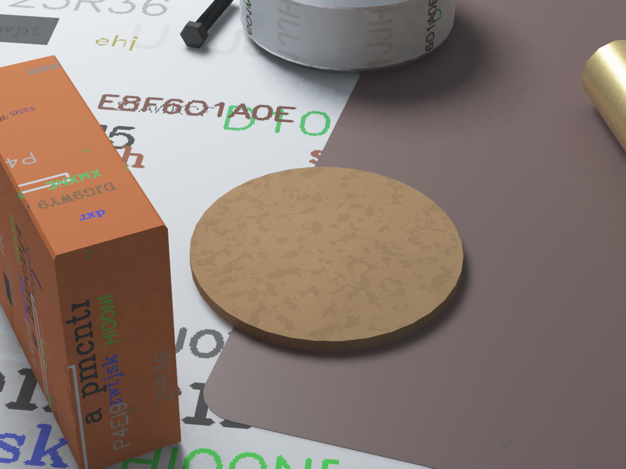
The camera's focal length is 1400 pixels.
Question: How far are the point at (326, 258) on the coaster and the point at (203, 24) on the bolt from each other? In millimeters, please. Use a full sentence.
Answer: Between the point at (326, 258) on the coaster and the point at (203, 24) on the bolt, the distance is 145 mm.

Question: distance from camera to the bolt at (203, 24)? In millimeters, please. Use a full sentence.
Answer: The distance from the camera to the bolt at (203, 24) is 544 mm.

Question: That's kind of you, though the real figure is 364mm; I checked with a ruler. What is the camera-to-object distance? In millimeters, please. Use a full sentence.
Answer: Seen from the camera, the bolt at (203, 24) lies at a depth of 364 mm.

